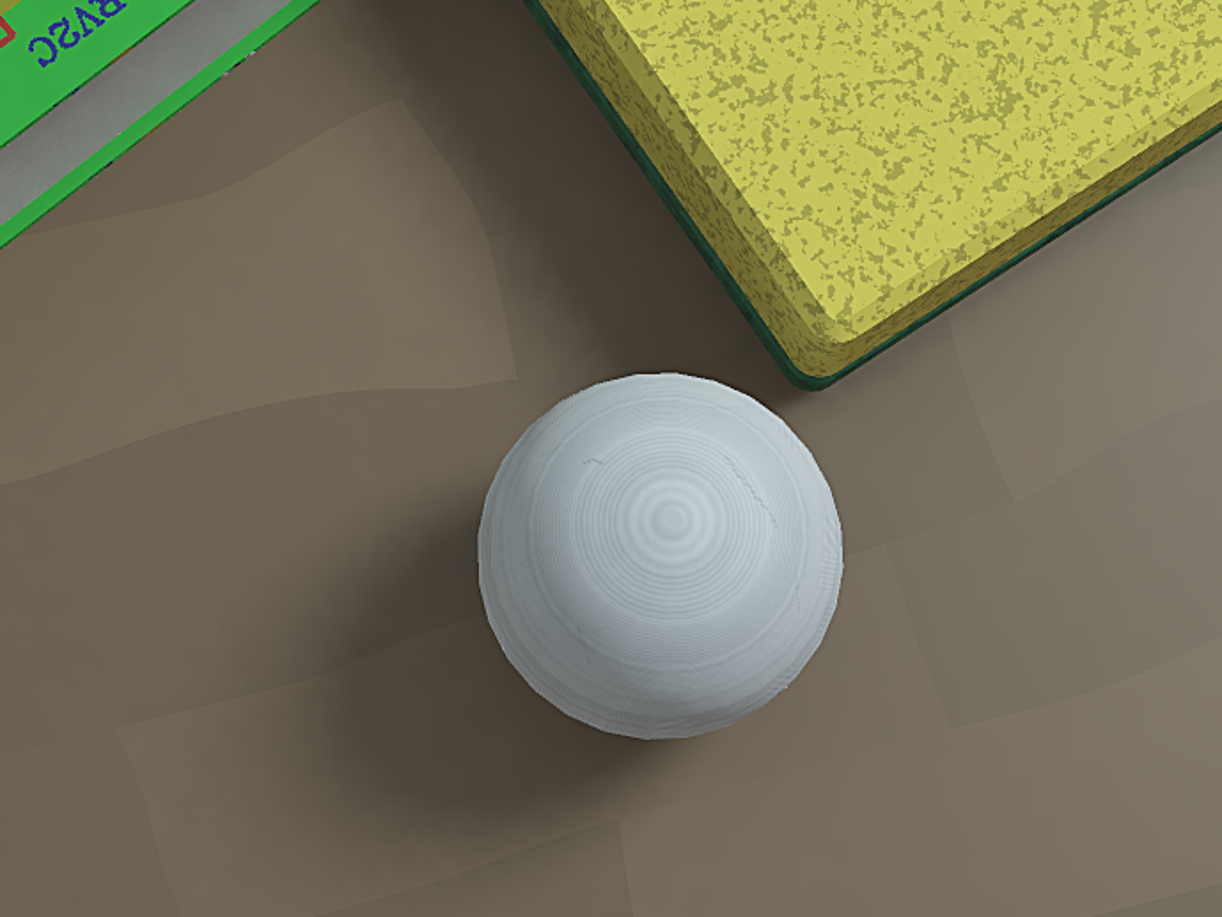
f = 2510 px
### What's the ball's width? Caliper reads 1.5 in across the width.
1.5 in

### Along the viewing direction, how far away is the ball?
10 in

